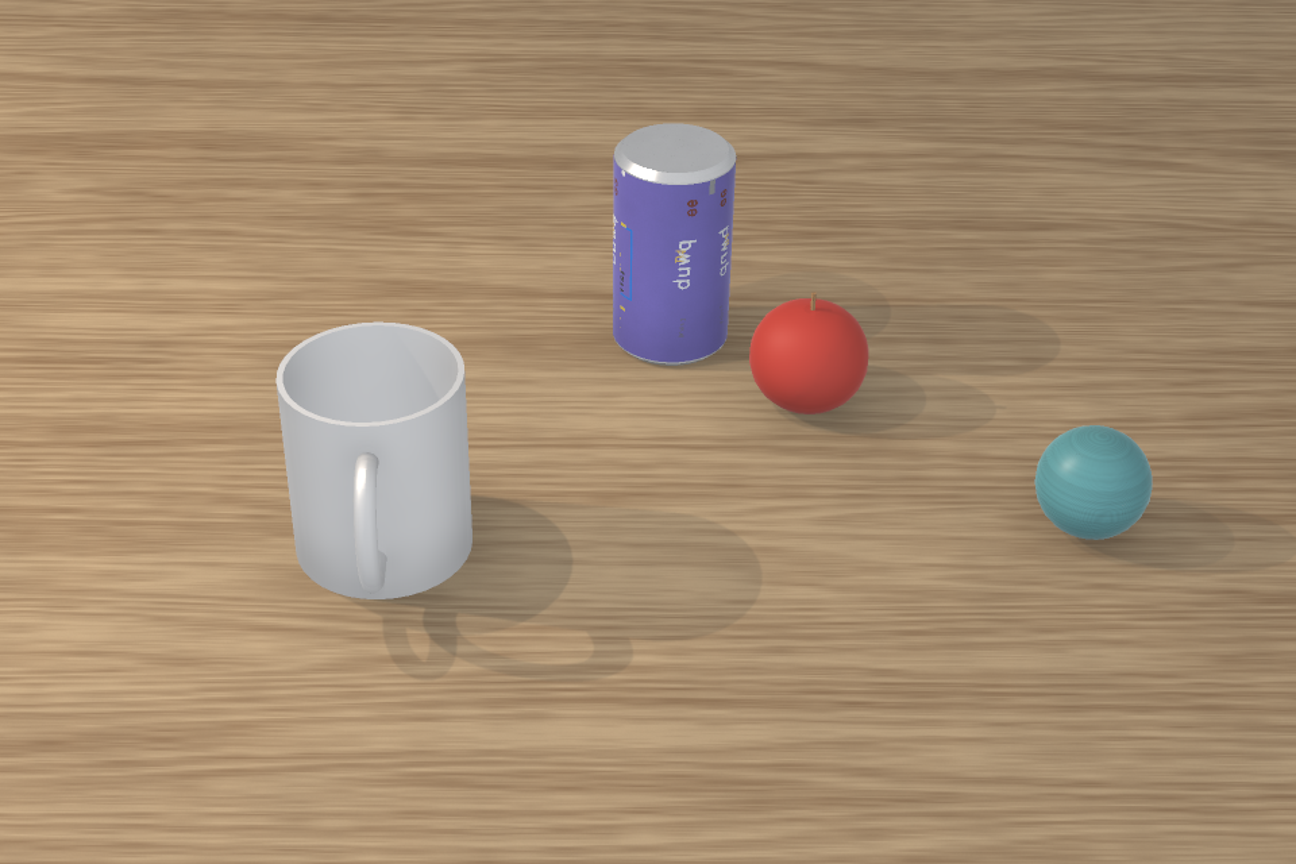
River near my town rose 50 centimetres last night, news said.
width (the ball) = 5.5 centimetres
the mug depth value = 86.1 centimetres
